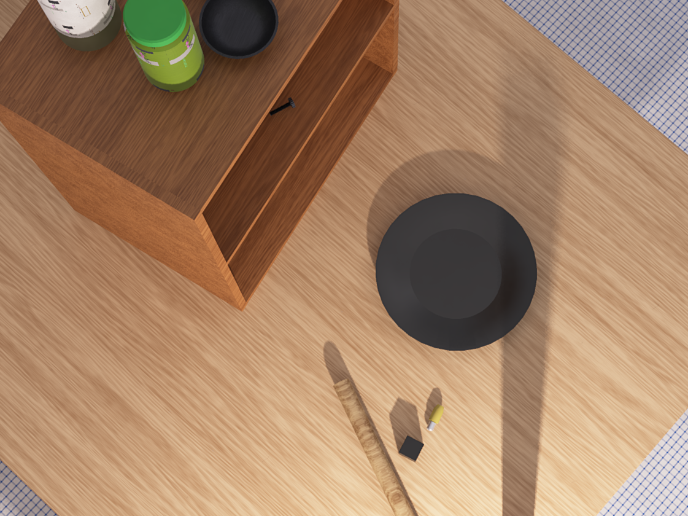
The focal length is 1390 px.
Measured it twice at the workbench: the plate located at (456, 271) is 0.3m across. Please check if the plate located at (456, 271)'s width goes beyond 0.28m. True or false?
true

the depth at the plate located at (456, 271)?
about 2.62m

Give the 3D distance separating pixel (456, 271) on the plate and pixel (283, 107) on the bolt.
about 0.51m

